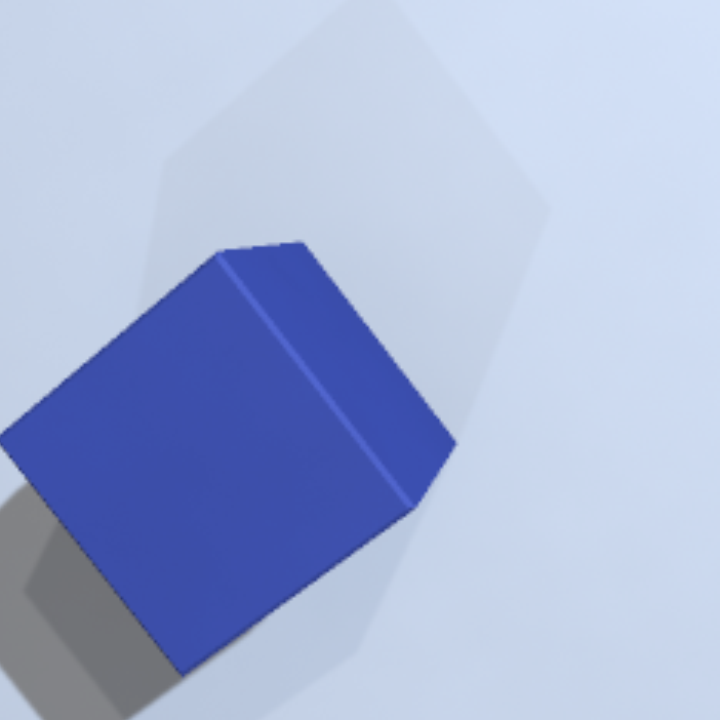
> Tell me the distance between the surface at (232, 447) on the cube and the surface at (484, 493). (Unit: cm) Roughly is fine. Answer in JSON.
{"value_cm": 8}
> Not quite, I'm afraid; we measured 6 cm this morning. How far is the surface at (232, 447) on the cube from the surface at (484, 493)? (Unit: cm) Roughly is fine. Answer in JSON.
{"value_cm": 6}
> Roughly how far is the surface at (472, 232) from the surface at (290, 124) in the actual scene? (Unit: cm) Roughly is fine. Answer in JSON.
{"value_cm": 4}
